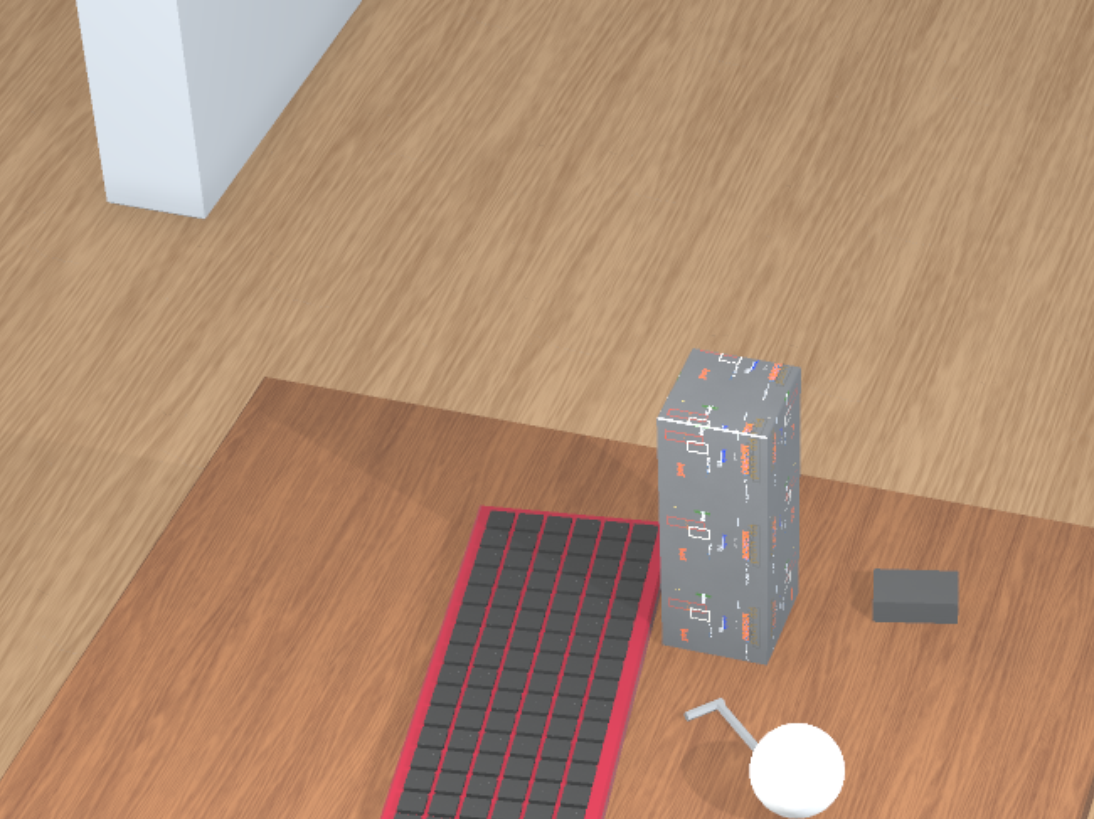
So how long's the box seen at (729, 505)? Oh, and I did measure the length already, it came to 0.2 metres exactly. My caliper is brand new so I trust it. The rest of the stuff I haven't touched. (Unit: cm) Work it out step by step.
True size = 20.0 cm, as given
There's nothing to calculate: the length is 20.0 cm.
